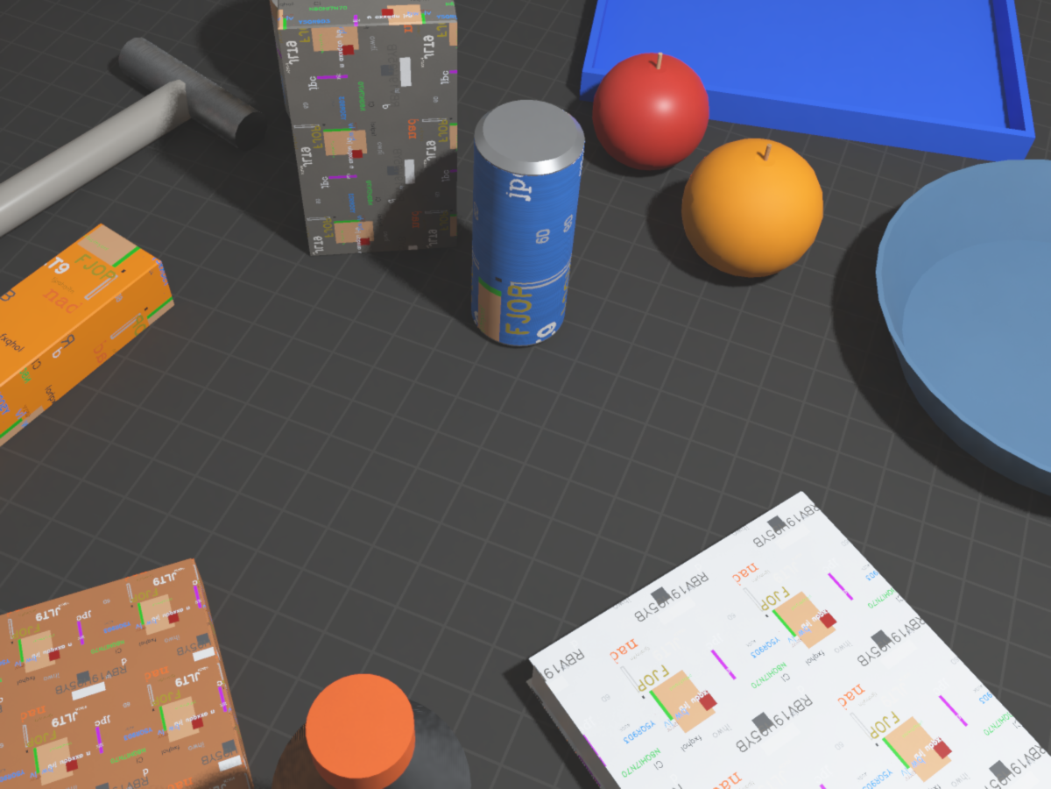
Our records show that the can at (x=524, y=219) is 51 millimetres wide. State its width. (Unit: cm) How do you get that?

True span = 5.1 cm (as stated)
So the width is 5.1 cm.
